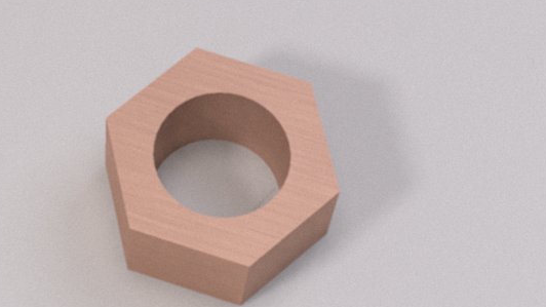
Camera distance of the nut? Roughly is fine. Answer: 0.35 meters.
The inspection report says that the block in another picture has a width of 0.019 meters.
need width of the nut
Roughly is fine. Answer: 0.04 meters.
